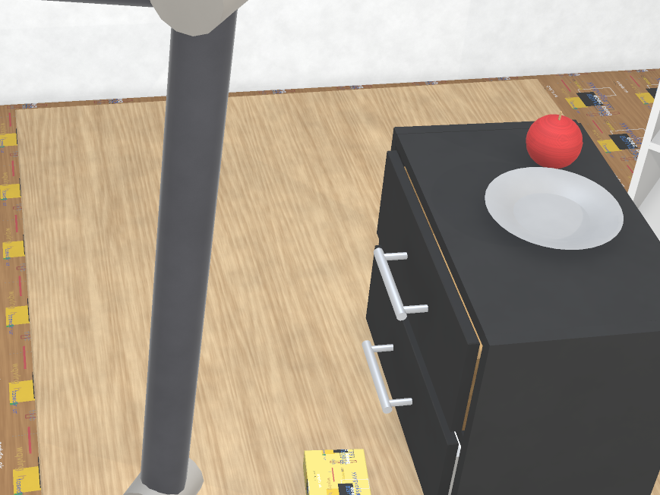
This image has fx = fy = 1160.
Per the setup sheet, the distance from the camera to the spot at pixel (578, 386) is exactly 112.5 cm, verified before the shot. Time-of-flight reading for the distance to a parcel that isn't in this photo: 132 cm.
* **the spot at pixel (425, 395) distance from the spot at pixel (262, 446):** 21.5 cm.
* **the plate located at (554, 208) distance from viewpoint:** 123.7 cm.
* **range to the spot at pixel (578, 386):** 112.5 cm.
